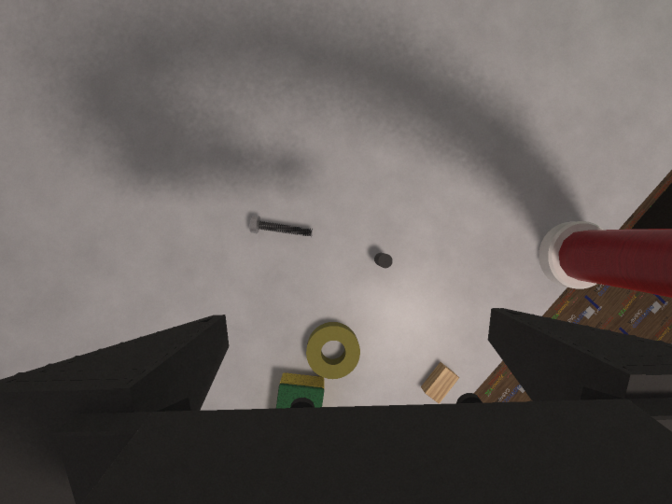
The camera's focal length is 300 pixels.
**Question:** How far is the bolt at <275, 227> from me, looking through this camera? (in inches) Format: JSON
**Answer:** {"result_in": 14.7}

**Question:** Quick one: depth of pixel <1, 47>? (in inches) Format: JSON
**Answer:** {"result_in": 14.4}

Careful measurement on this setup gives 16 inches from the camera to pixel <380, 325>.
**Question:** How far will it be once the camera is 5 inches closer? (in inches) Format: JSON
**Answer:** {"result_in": 11}

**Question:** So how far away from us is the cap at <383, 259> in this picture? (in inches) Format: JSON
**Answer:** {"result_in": 14.7}

